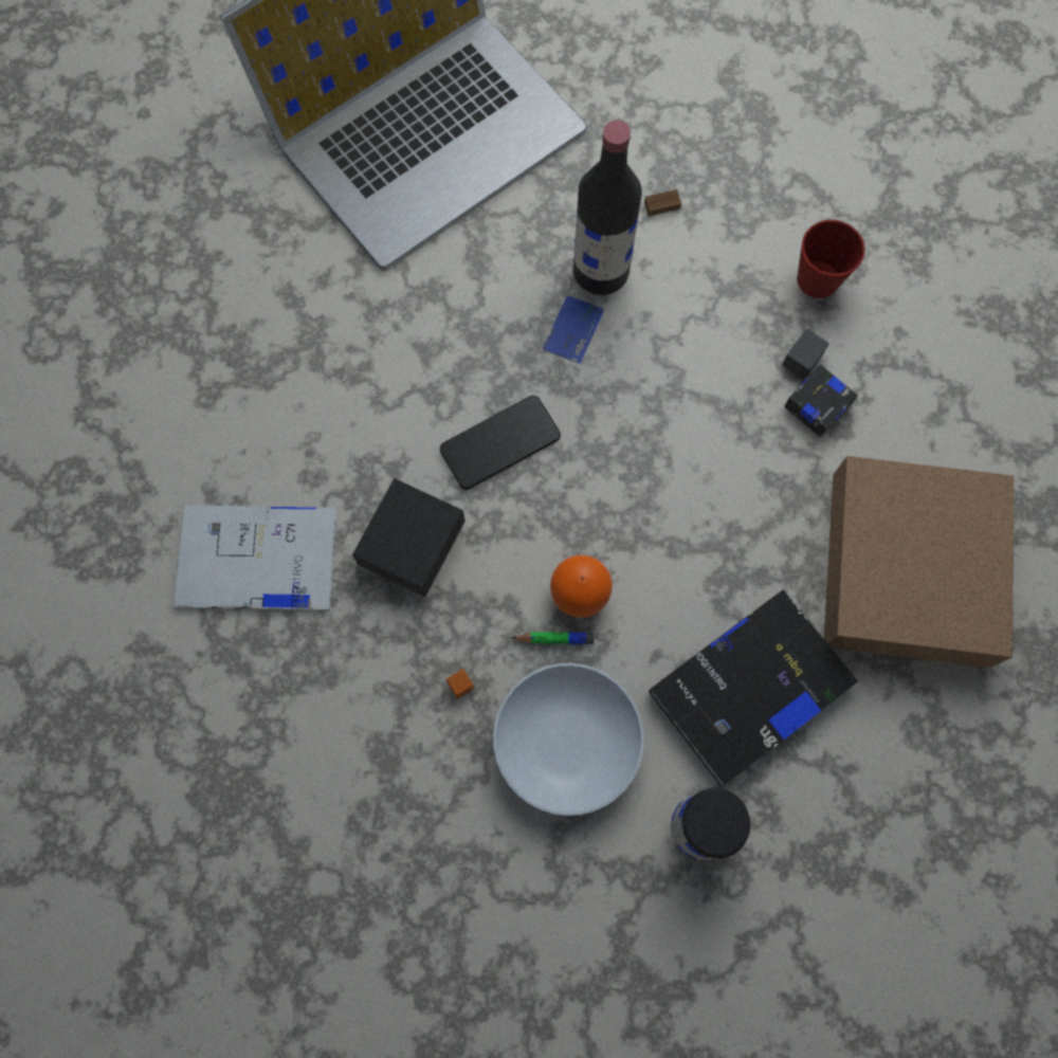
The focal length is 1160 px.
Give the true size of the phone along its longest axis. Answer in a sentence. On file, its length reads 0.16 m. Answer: The answer is 0.16 m.
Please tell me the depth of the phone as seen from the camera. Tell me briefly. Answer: 1.62 m from the camera.
